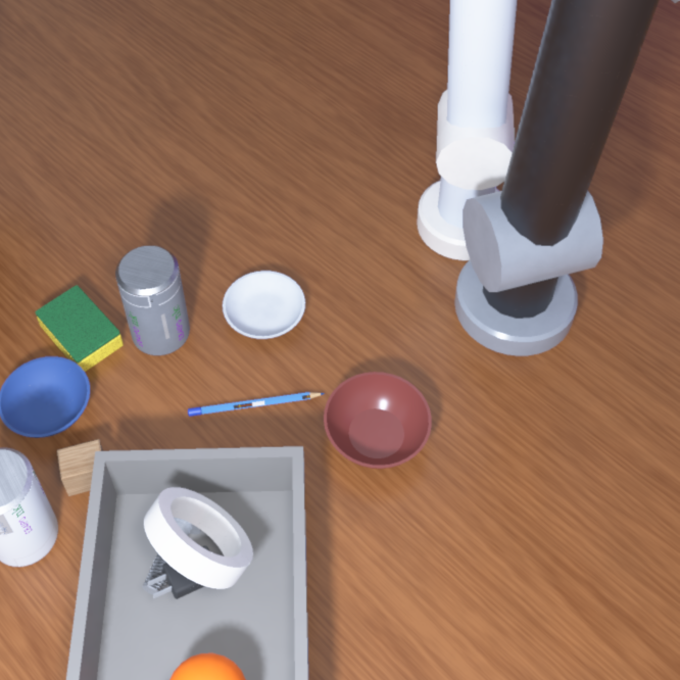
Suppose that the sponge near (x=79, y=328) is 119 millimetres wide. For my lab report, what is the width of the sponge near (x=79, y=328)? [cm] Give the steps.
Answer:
True span = 11.9 cm (from the question)
There's nothing to calculate: the width is 11.9 cm.
